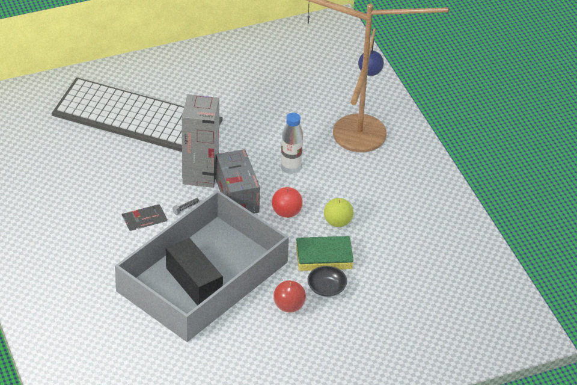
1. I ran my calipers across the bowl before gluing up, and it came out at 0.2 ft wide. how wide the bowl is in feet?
0.2
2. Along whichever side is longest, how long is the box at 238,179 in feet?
0.3
